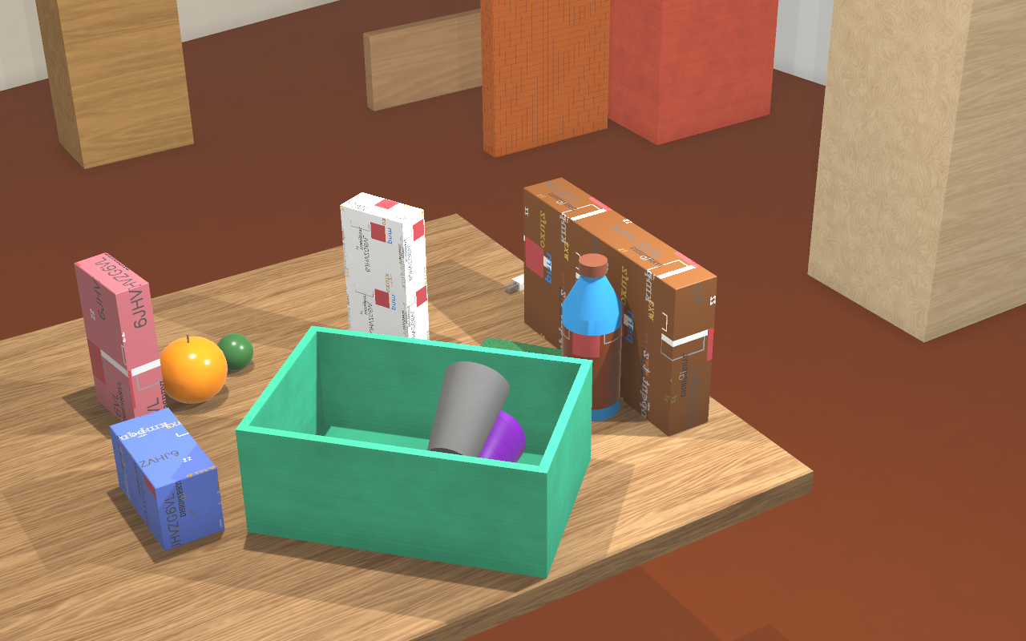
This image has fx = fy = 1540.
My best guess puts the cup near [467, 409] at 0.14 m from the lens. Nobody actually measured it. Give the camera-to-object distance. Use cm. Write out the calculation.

Actual span ≈ 5.9 cm
Edge pixels: (437, 403), (497, 417)
Span in the image = √((497 − 437)² + (417 − 403)²) = 62 px
Distance = focal length × actual span ÷ span in the image = 1540 × 5.9 ÷ 62 = 146.5 cm
